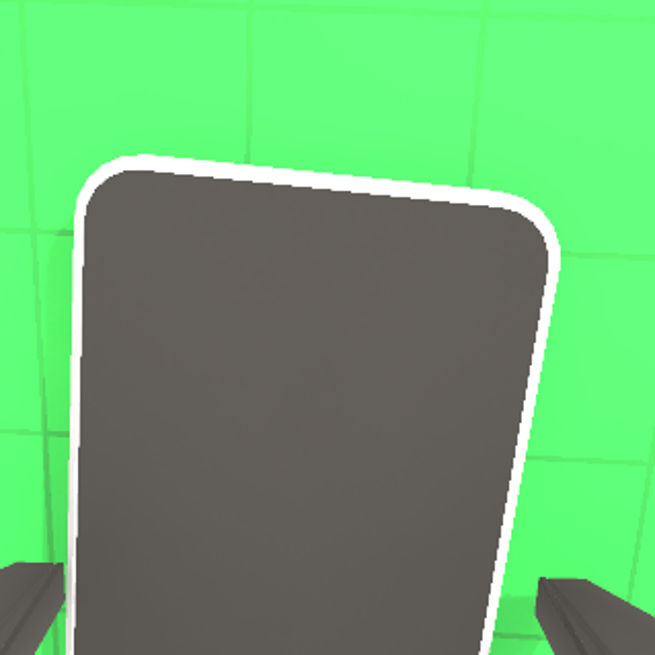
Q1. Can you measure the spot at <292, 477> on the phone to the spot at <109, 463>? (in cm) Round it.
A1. ~3cm

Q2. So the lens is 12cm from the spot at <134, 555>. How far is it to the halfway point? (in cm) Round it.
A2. 6cm

